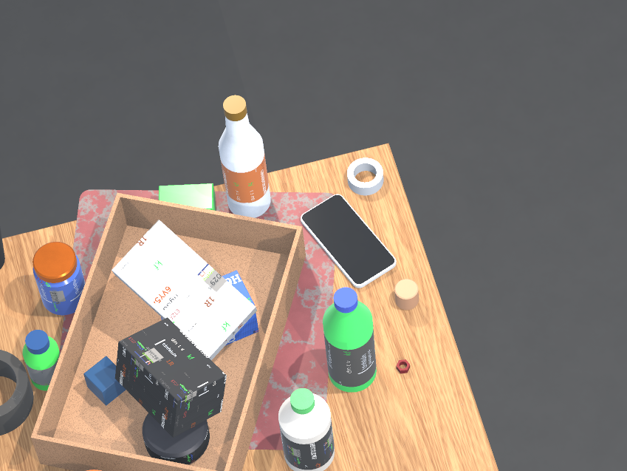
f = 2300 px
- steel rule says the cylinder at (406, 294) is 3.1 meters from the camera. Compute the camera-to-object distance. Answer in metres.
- 3.1 meters
